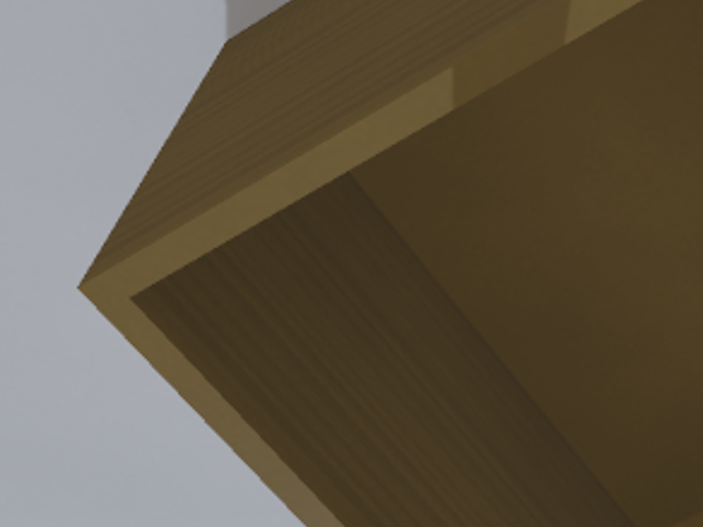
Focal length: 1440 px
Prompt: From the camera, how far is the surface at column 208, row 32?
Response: roughly 18 centimetres

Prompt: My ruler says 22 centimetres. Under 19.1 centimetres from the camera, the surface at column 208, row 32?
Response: no

